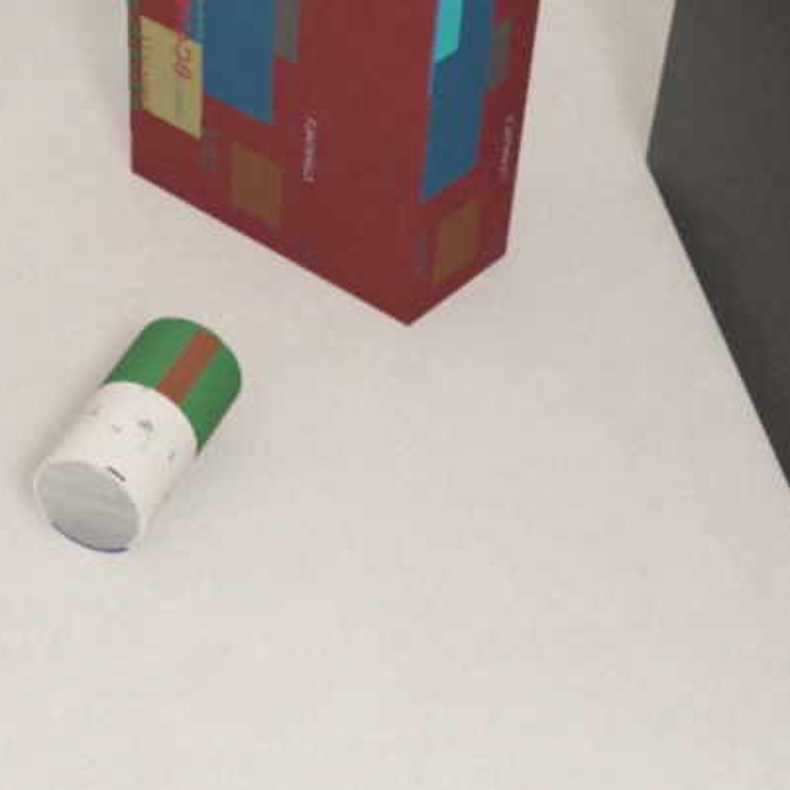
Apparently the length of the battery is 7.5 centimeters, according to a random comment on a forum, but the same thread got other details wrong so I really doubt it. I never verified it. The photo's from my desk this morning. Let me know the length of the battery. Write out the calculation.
Distance ≈ 42.9 cm
Opposite edges: (67, 537), (208, 328)
Apparent span = sqrt((208 - 67)^2 + (537 - 328)^2) = 252 px
Focal length ≈ 2010 px
Physical span = distance * apparent span / focal length = 42.9 * 252 / 2010 = 5.4 cm
